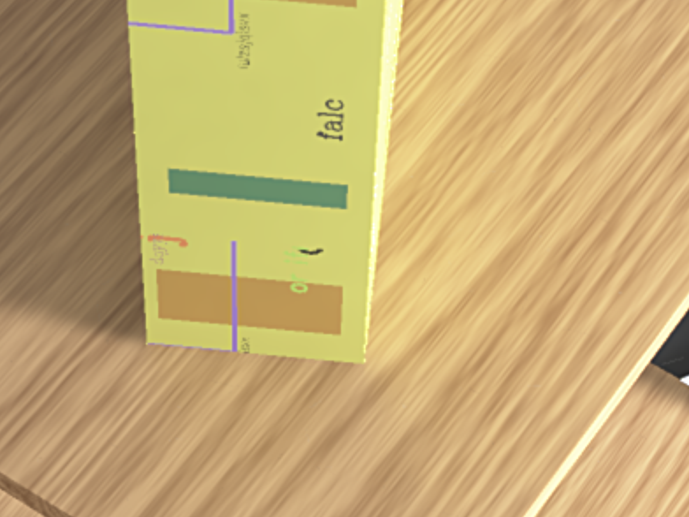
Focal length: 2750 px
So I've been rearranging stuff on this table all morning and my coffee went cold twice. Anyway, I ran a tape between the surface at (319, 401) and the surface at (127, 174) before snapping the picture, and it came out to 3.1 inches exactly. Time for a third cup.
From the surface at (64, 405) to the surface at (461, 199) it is 4.3 inches.
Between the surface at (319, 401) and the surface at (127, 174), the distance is 3.1 inches.
